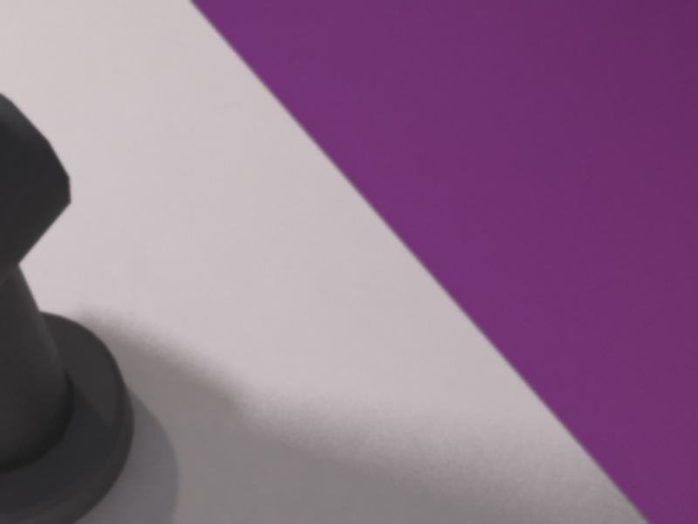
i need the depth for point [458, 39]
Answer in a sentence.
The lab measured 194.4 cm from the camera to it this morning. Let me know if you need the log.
Point [458, 39] sits 194.4 cm from the camera.
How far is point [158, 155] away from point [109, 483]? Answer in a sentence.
The vector from point [158, 155] to point [109, 483] has a length of 20.6 cm.
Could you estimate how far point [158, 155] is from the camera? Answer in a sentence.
The camera is separated from point [158, 155] by 67.5 cm.
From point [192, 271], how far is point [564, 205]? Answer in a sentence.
From point [192, 271] to point [564, 205] it is 120.4 cm.
